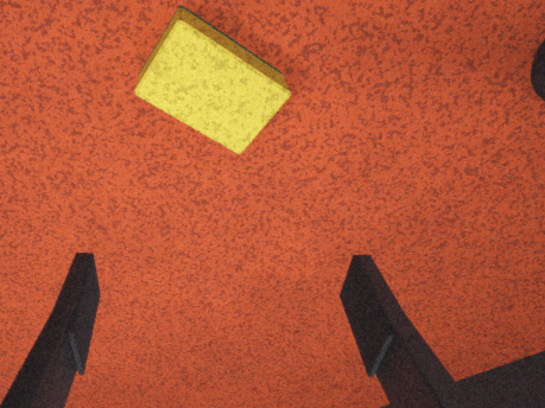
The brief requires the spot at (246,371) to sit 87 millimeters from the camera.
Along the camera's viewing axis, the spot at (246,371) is 615 millimeters out.
